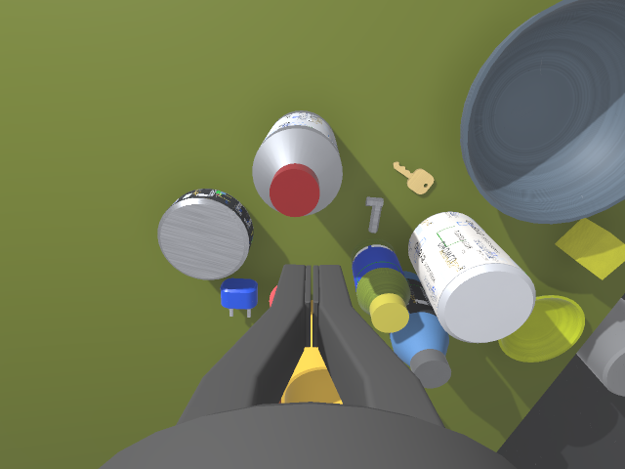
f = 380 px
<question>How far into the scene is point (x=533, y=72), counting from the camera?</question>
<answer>31.2 centimetres.</answer>
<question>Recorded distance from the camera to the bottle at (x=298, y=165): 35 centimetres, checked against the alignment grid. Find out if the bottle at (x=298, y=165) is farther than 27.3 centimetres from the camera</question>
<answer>Yep.</answer>
